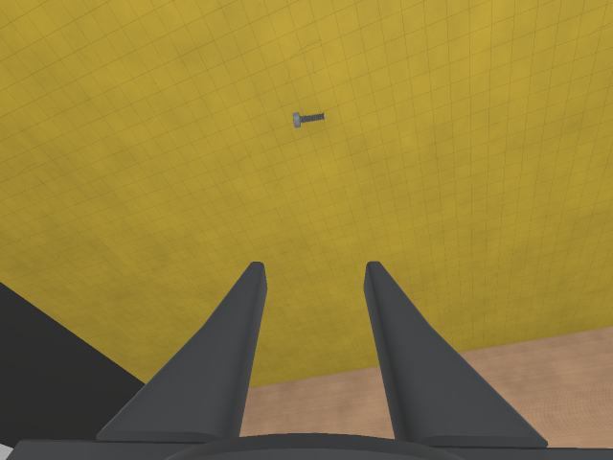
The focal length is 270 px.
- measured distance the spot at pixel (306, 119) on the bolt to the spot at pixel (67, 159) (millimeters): 291
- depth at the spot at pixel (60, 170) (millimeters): 334
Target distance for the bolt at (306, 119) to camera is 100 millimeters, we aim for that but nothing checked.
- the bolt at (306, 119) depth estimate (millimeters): 286
